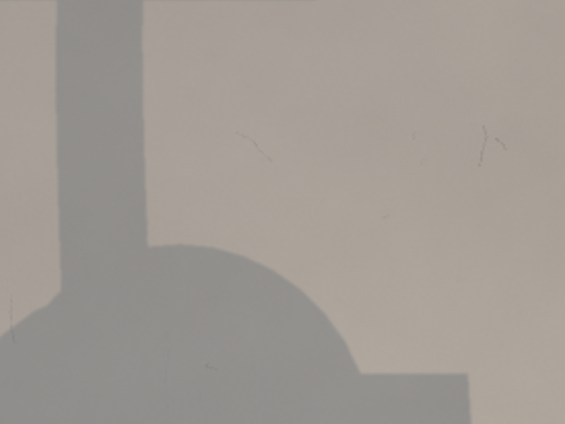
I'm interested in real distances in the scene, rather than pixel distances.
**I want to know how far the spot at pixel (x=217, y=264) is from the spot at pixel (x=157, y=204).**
0.8 inches.

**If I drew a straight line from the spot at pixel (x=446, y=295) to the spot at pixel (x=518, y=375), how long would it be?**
1 inch.

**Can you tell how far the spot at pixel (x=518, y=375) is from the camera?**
8.8 inches.

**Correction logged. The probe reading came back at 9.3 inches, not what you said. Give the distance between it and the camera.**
9.3 inches.

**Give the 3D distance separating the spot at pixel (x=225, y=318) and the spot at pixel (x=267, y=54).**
2.8 inches.

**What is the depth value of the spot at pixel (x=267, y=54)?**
9.9 inches.

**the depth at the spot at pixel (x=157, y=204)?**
9.7 inches.

